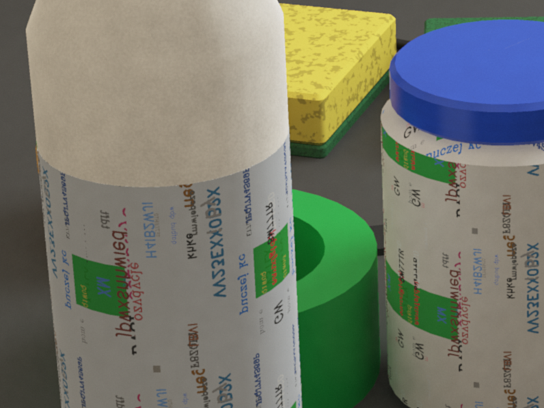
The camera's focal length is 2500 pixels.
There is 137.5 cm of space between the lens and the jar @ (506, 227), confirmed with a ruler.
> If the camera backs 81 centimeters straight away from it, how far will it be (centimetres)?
That would be 218.5 centimeters.
